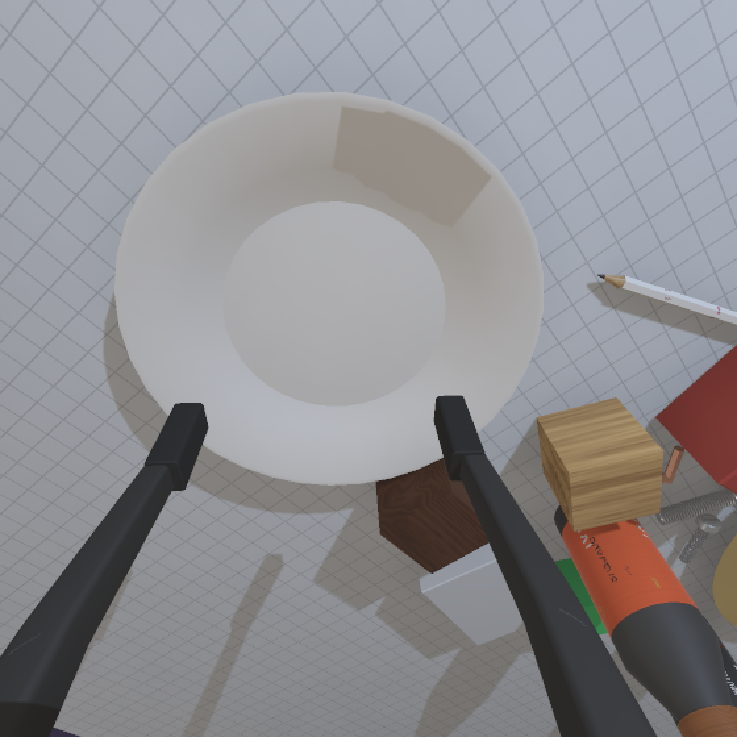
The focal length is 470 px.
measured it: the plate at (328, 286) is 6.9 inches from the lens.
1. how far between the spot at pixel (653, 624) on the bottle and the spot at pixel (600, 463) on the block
2.6 inches
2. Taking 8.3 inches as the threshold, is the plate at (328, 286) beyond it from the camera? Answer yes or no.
no
